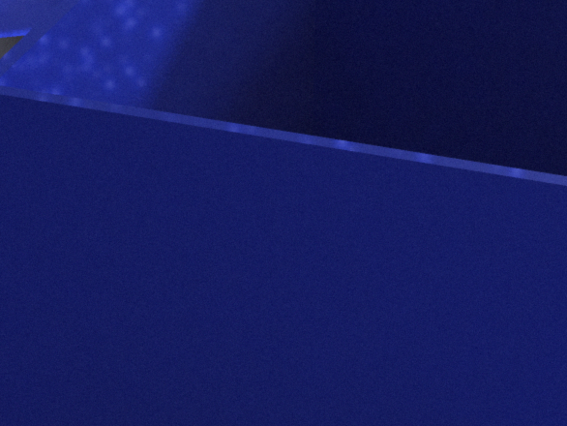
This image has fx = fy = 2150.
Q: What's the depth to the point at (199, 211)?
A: 28.2 inches
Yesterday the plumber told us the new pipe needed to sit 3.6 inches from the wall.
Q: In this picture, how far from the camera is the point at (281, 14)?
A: 40.8 inches
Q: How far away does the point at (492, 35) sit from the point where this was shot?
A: 42.1 inches
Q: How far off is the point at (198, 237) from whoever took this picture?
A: 28.4 inches
